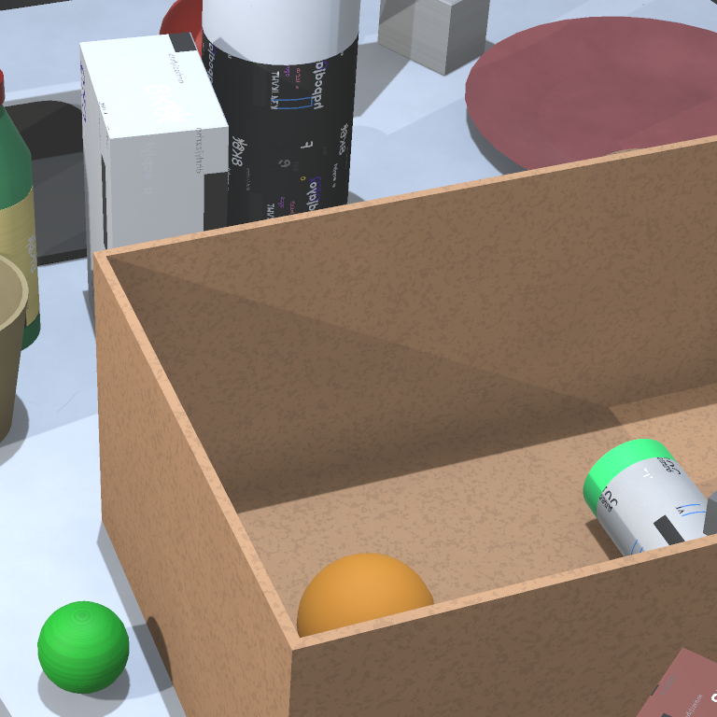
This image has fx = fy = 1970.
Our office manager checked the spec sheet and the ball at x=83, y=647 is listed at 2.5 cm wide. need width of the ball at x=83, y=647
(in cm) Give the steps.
Physical size = 2.5 cm (from the question)
So the width is 2.5 cm.
